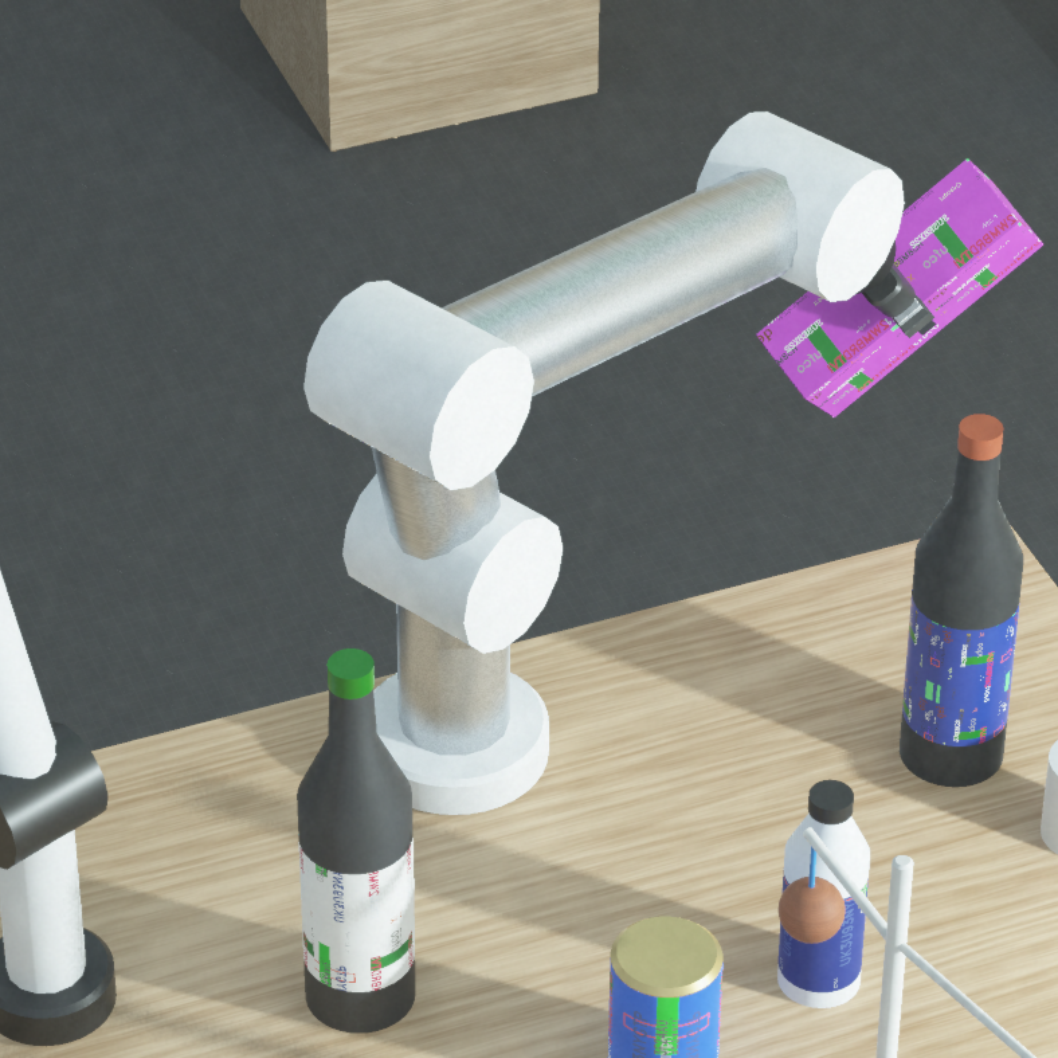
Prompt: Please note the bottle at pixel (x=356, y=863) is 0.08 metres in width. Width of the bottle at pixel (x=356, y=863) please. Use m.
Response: 0.08 metres

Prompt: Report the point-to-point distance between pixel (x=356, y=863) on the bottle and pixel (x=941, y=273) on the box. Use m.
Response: 0.83 metres

